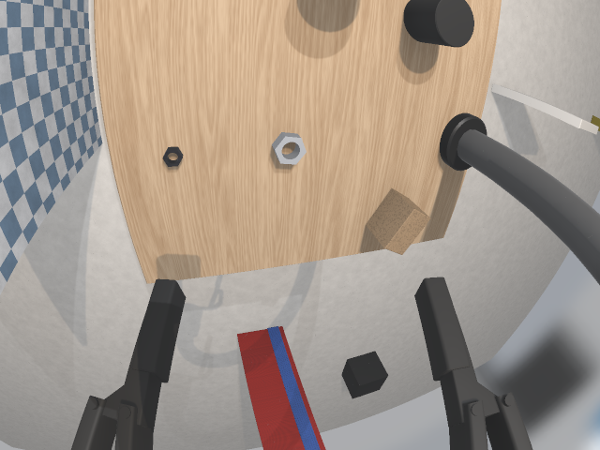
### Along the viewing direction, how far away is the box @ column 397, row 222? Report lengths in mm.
About 390 mm from the camera.

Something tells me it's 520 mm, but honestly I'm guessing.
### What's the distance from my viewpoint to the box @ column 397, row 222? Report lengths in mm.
It's about 390 mm away.

